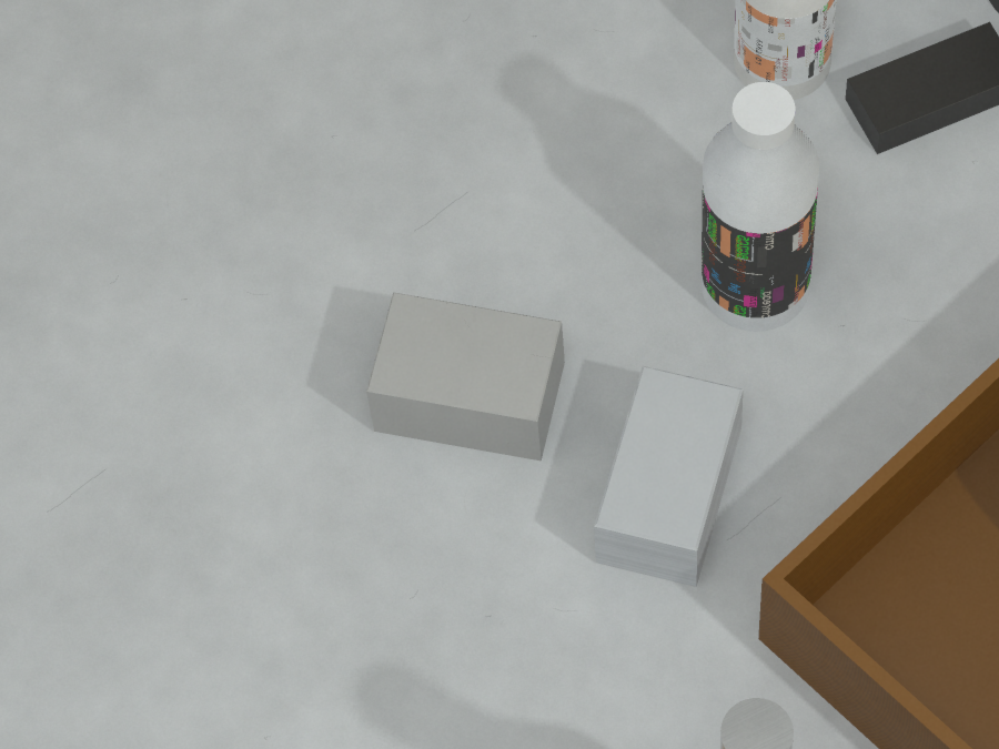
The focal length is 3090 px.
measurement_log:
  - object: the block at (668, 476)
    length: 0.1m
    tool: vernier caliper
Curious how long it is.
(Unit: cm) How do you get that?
Physical size ~ 10.0 cm, as given
So the length is 10.0 cm.
